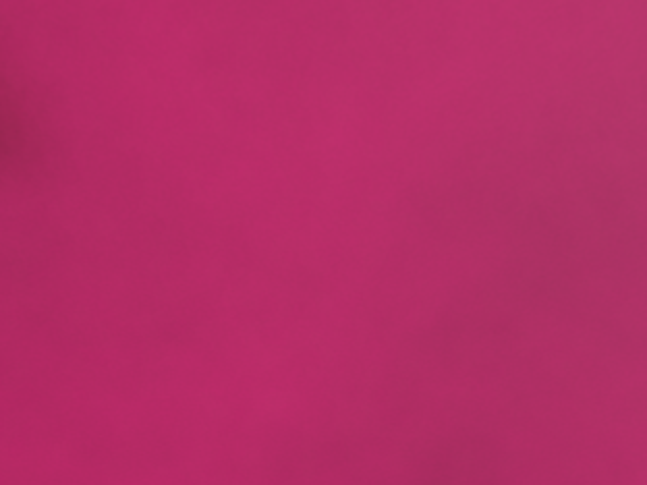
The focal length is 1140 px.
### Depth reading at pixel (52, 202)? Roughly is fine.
Roughly 19 cm from the viewpoint.

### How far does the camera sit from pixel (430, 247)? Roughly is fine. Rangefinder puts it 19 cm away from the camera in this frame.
The camera is 19 cm from pixel (430, 247).

